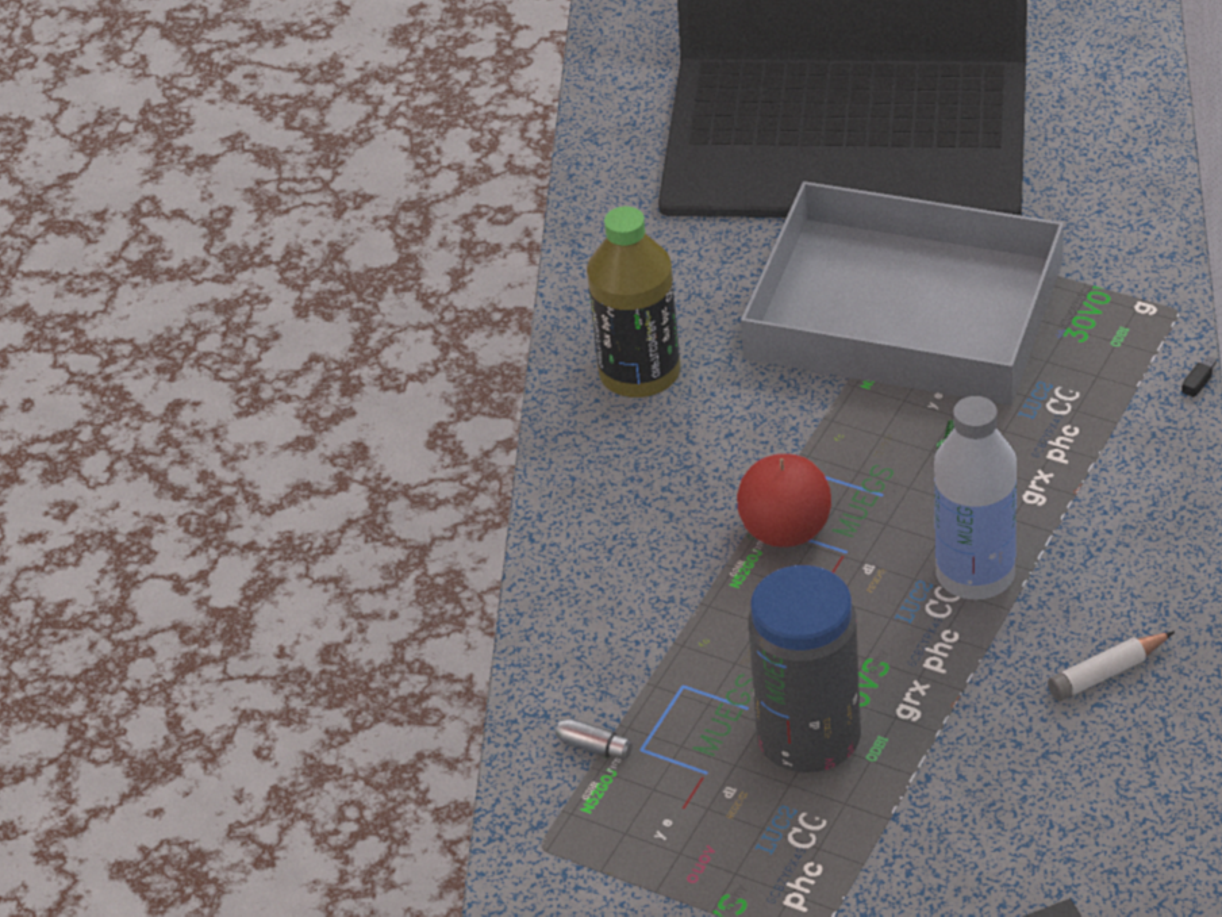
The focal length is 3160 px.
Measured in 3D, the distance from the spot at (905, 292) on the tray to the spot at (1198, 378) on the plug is 0.25 m.
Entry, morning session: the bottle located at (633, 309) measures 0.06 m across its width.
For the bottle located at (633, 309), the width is 0.06 m.
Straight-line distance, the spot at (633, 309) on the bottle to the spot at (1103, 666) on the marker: 0.44 m.
